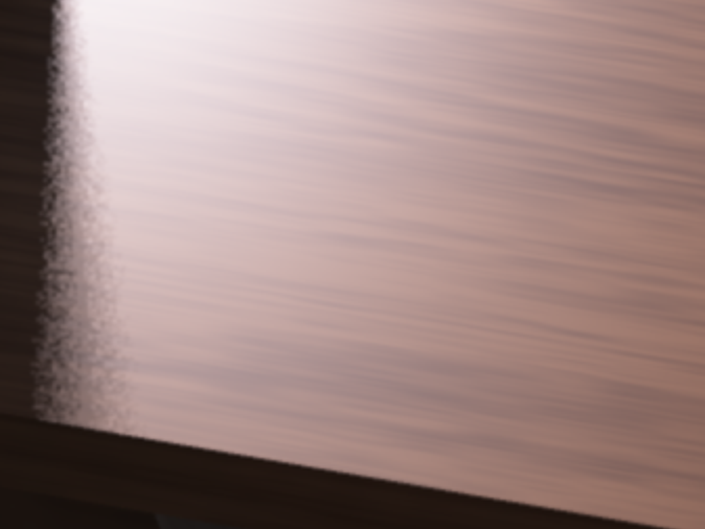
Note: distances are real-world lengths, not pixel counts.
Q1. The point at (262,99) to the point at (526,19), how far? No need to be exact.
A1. about 0.03 metres

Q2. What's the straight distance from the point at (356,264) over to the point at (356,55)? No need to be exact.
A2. about 0.03 metres

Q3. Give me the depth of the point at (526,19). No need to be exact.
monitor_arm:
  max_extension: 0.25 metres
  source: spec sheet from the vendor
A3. about 0.41 metres

